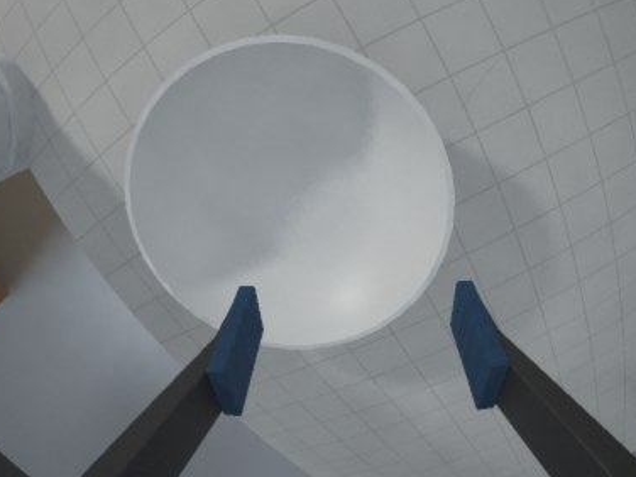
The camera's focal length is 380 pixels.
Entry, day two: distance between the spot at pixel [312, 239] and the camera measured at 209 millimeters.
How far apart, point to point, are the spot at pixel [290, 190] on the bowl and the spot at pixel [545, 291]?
Between the spot at pixel [290, 190] on the bowl and the spot at pixel [545, 291], the distance is 178 millimeters.
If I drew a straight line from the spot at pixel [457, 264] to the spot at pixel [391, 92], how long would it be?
Taking depth into account, the spot at pixel [457, 264] and the spot at pixel [391, 92] are 118 millimeters apart.
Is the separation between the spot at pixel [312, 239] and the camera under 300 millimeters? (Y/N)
Y
